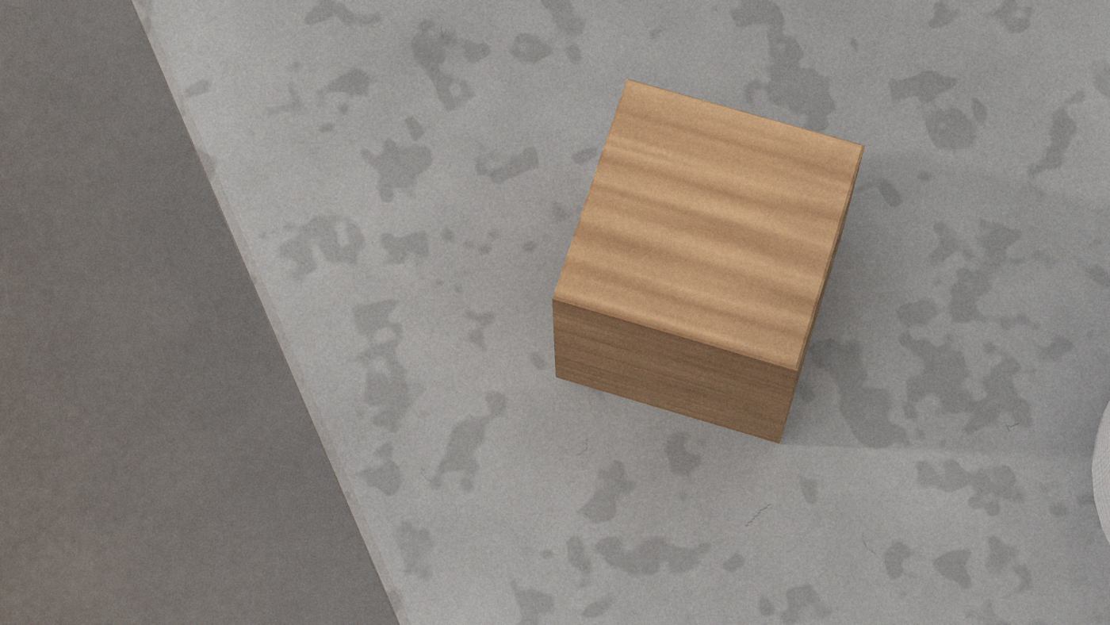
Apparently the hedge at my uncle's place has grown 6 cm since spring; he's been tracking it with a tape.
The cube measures 5 cm across.
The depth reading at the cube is 45 cm.
